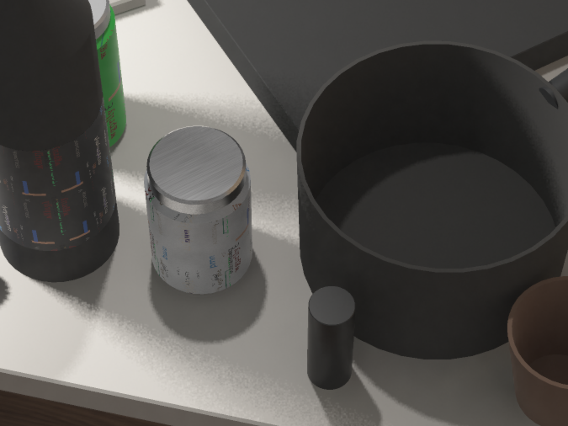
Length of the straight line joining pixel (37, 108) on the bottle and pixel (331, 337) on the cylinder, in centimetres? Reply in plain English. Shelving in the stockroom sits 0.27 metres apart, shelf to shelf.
Going straight from pixel (37, 108) on the bottle to pixel (331, 337) on the cylinder covers 24.4 centimeters.
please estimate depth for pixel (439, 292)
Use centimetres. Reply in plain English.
The camera depth at pixel (439, 292) is 120.5 centimeters.
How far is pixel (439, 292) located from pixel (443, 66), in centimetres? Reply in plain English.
The straight-line distance between pixel (439, 292) and pixel (443, 66) is 19.5 centimeters.
